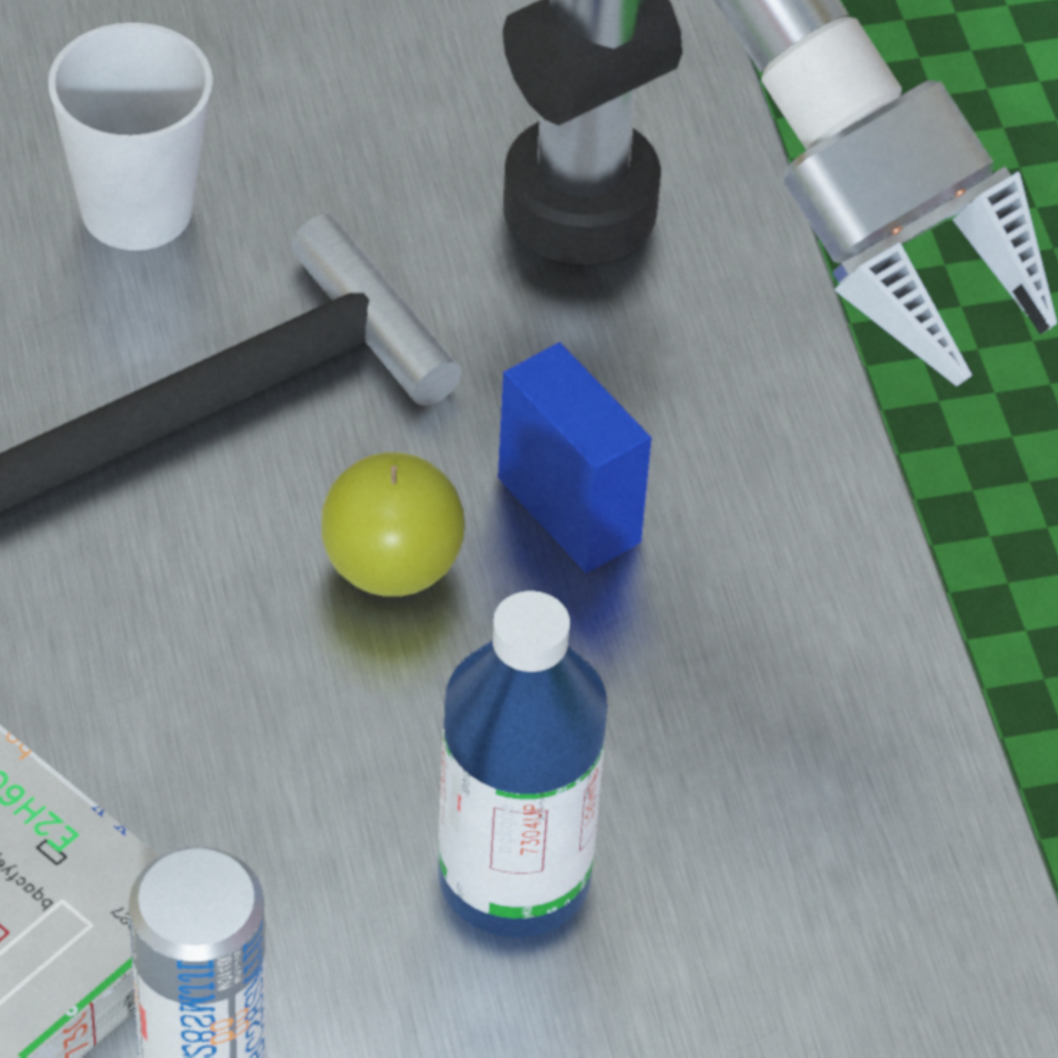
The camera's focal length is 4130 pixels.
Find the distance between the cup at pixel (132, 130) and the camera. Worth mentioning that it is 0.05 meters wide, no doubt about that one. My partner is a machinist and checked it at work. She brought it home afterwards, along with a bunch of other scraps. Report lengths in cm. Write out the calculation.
Physical size ≈ 5.0 cm (from the question)
Opposite edges: (57, 124), (201, 147)
Size in the image = √((201 - 57)² + (147 - 124)²) = 146 px
Distance from the camera = focal length × physical size / size in the image = 4130 × 5.0 / 146 = 141.4 cm
